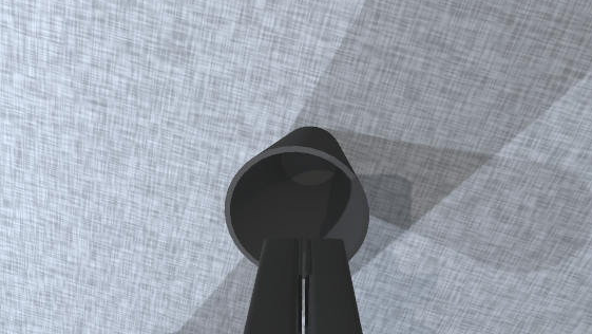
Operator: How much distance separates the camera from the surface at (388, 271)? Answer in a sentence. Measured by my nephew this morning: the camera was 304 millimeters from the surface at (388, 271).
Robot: It's 304 millimeters away.
